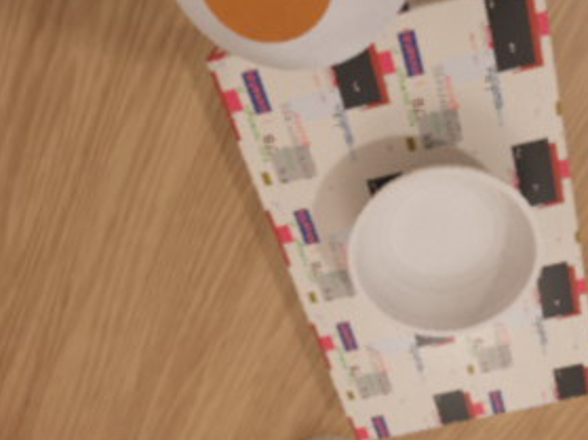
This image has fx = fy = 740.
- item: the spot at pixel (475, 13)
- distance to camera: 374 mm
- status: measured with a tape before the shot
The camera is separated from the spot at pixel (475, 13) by 374 mm.
